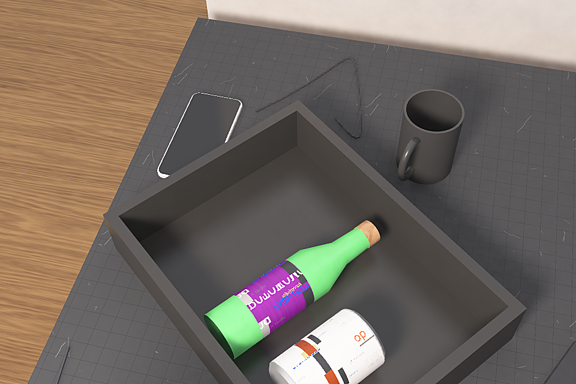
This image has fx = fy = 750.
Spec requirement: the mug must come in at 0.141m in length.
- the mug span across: 0.073m
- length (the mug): 0.127m
